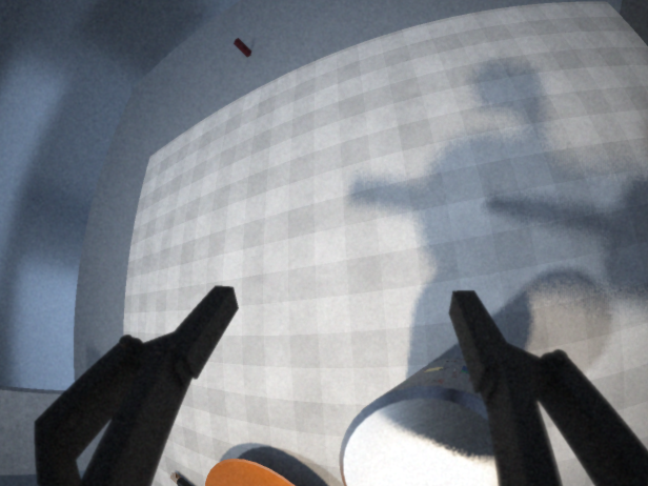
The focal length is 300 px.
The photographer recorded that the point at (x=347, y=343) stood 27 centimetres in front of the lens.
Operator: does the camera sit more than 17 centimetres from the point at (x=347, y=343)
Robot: yes
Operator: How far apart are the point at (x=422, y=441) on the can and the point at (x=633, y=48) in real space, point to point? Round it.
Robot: 48 centimetres
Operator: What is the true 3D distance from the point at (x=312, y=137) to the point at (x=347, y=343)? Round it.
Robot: 25 centimetres
